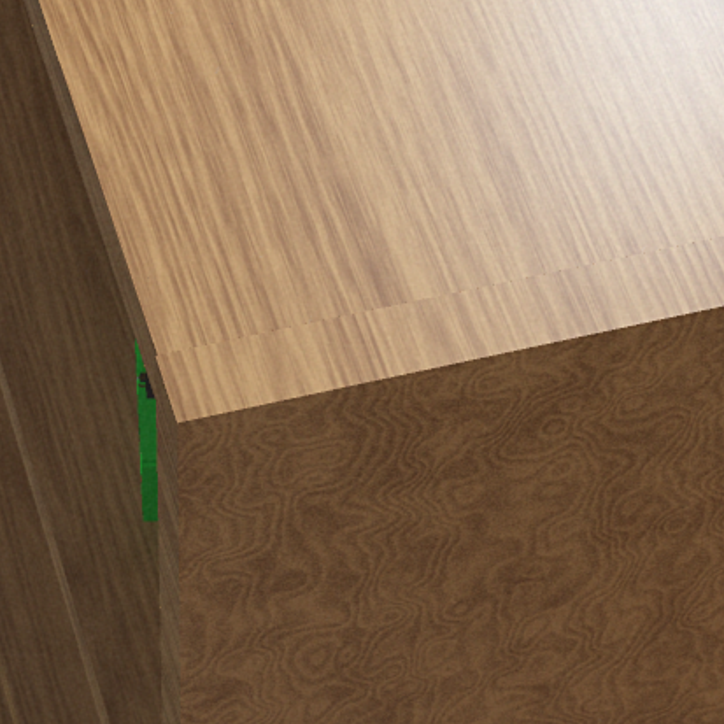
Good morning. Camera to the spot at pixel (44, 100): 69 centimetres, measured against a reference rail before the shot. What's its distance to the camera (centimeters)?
69

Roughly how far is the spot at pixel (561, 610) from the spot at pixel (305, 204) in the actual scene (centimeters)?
8.2

